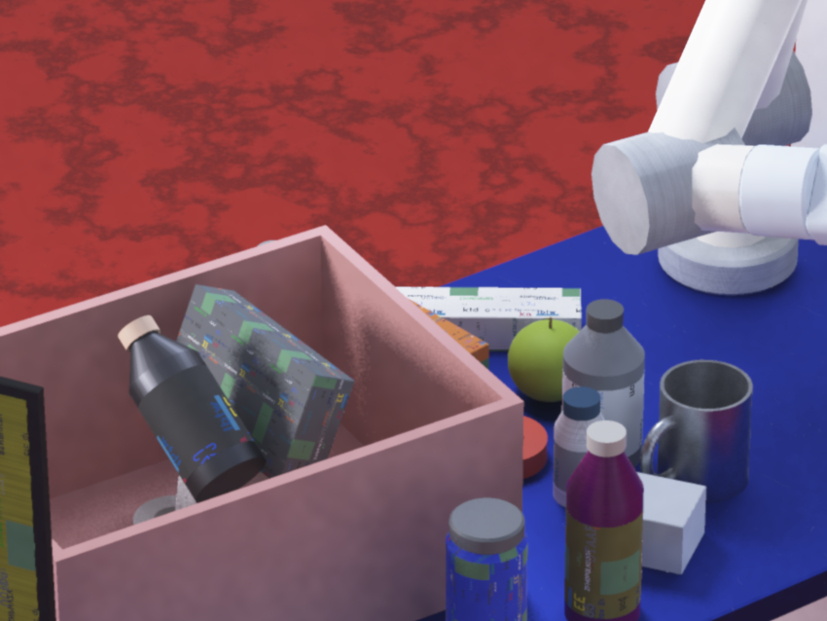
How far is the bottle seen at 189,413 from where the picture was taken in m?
3.52

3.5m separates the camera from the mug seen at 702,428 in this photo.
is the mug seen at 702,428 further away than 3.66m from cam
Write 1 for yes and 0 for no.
0

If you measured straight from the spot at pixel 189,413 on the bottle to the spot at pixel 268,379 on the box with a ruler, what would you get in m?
0.08

